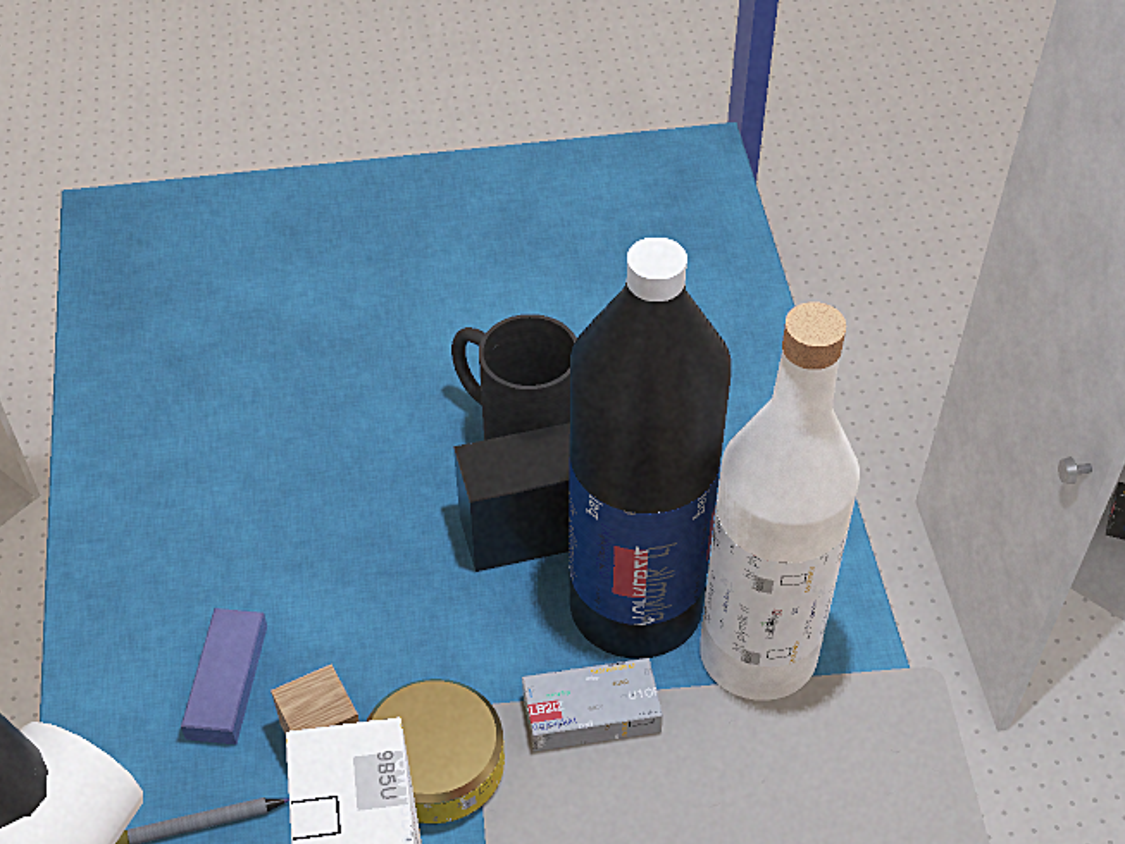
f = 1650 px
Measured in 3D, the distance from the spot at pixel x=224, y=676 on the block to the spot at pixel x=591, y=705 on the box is 231 mm.
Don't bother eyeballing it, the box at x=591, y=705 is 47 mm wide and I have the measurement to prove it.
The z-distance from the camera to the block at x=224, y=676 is 1022 mm.
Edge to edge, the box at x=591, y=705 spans 47 mm.
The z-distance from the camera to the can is 972 mm.
